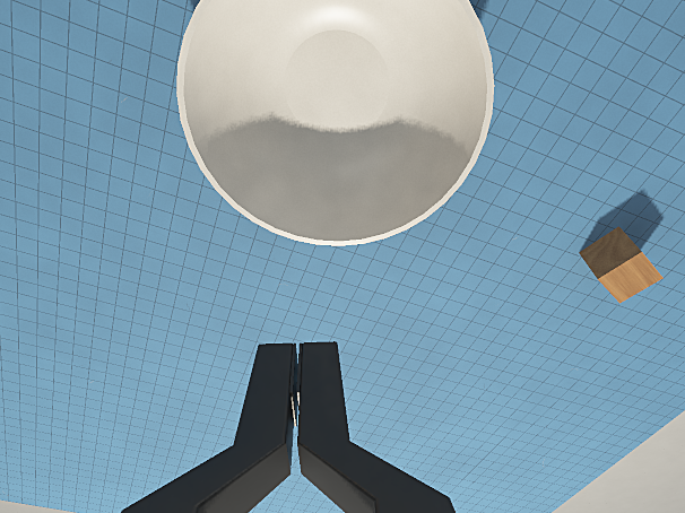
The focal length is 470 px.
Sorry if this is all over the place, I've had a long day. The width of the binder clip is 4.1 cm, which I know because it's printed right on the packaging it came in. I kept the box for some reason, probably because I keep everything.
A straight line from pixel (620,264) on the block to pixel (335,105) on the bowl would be 19.7 cm long.
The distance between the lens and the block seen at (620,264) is 28.7 cm.
